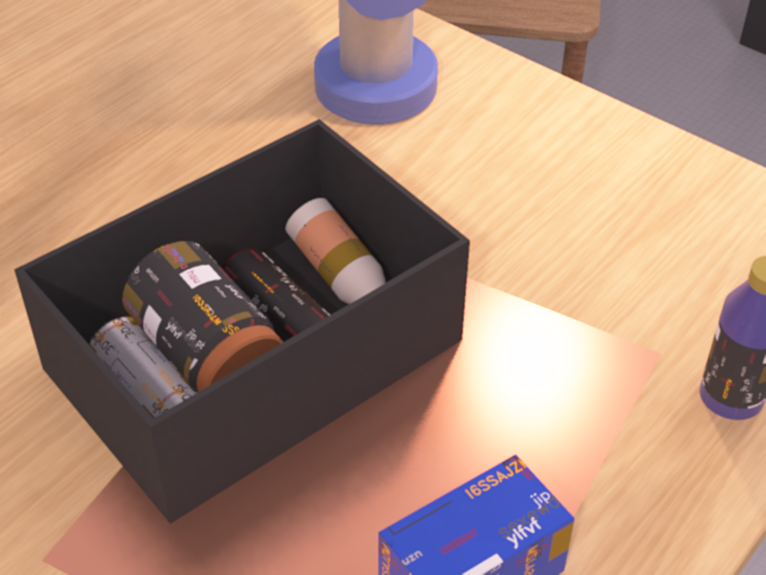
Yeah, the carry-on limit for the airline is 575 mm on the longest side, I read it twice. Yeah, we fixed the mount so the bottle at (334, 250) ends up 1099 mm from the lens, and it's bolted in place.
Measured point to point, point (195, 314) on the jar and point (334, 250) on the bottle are 177 mm apart.
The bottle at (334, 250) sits 1099 mm from the camera.
